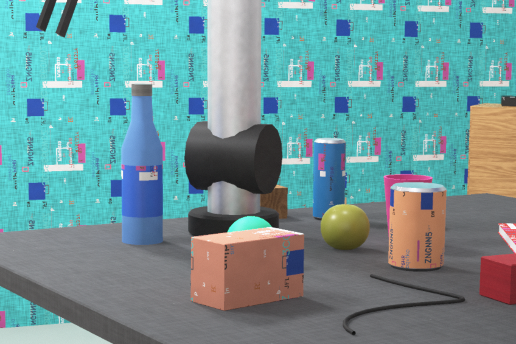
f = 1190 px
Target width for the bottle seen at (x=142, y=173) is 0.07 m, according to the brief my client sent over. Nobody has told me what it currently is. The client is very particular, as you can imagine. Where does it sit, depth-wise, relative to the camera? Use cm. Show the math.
True size ≈ 5.9 cm
Opposite edges: (122, 164), (162, 164)
Size in pixels = 162 − 122 = 40 px
Depth = focal length × true size ÷ size in pixels = 1190 × 5.9 ÷ 40 = 175.5 cm
